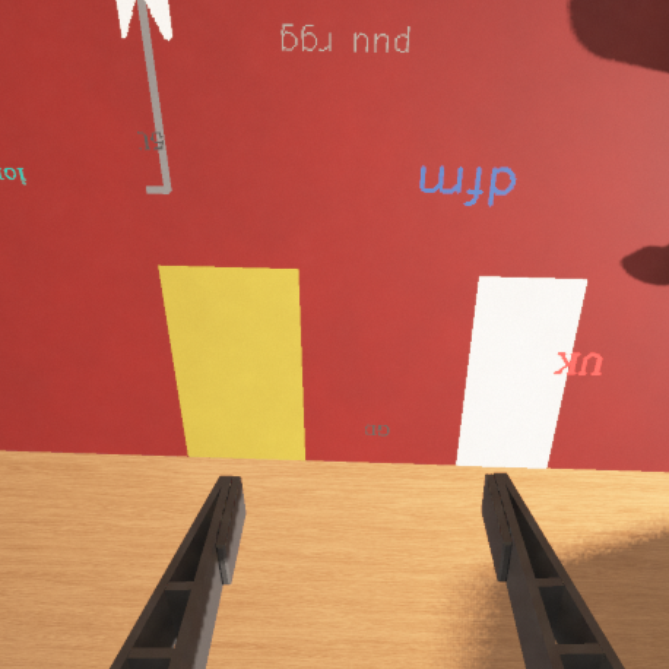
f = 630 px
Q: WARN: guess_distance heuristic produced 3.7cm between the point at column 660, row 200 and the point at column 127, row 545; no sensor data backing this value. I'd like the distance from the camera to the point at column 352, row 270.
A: I'd say 26.1cm.
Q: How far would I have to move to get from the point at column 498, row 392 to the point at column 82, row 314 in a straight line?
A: About 18.9cm apart.
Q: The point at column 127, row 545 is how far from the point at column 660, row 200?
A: Approximately 127.1cm.
